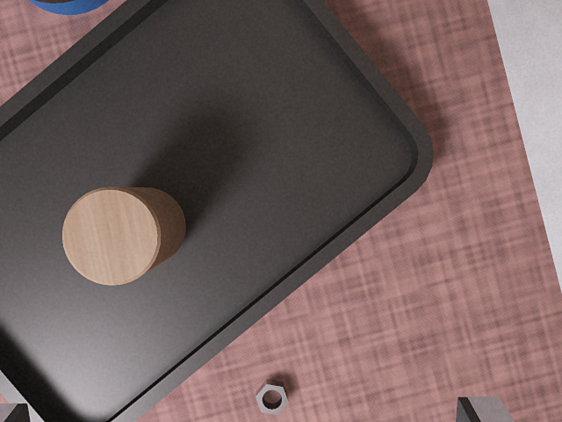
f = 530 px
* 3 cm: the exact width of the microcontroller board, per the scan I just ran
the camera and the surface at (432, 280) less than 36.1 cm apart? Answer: Yes
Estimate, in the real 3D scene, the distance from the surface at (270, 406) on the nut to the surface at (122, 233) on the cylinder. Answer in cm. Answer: Approx. 10.8 cm
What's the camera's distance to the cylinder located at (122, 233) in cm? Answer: Approx. 18.3 cm
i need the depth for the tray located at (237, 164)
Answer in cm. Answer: Approx. 23.3 cm
